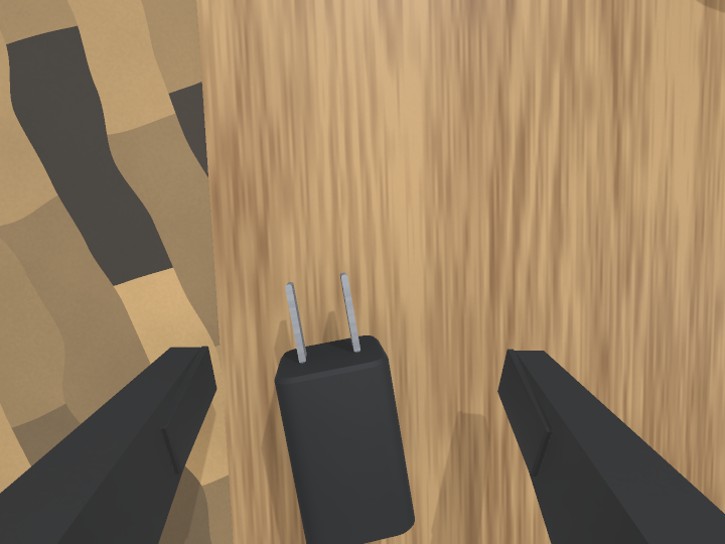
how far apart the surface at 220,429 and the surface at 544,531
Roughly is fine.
4 in
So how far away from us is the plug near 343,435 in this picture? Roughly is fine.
3 in
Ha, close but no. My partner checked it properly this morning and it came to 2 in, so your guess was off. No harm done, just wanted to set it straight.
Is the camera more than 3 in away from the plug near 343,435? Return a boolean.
false
